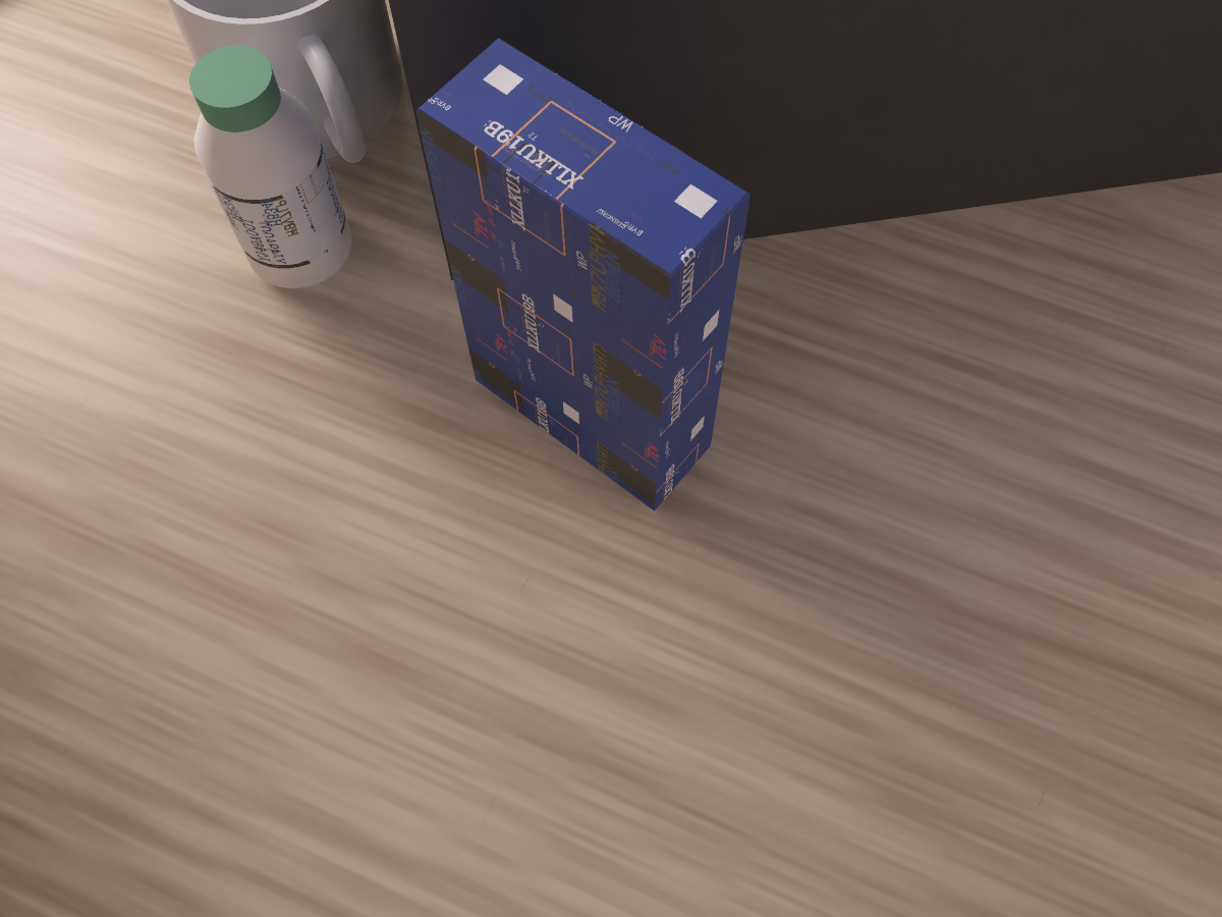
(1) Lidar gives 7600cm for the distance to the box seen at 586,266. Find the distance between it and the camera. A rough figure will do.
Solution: Roughly 35cm. The 7600cm figure must have the wrong number or unit.
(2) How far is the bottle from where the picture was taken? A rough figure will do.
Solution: Approx. 45cm
